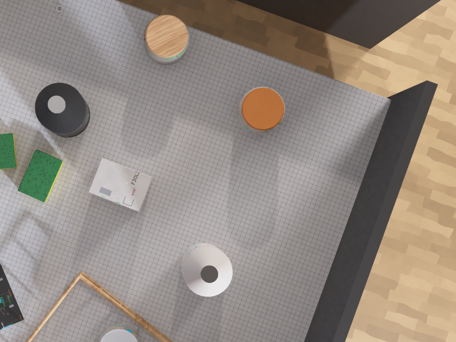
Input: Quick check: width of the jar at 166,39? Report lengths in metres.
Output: About 0.08 m
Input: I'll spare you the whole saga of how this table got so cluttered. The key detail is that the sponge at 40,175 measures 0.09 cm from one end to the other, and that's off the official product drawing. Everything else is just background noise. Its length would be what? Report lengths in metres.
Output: It looks closer to 0.09 m, so I'd double-check that 0.09 cm.
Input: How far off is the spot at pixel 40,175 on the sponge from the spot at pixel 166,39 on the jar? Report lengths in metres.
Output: About 0.36 m
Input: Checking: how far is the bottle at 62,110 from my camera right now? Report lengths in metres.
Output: About 2.4 m
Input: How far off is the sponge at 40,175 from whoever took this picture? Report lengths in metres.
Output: About 2.67 m
